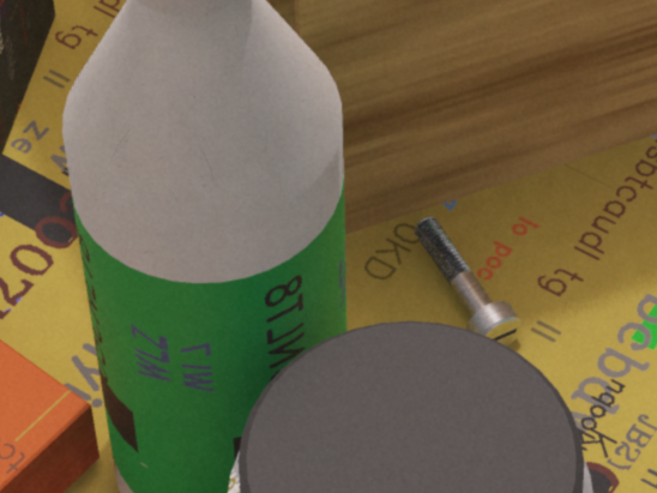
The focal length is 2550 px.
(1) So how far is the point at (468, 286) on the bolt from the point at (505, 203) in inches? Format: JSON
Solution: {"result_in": 1.7}
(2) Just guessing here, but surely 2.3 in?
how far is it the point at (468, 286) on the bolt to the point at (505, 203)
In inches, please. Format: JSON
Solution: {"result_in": 1.7}
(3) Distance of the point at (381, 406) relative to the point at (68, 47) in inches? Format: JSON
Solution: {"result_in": 10.3}
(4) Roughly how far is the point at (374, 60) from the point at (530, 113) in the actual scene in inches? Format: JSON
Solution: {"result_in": 2.7}
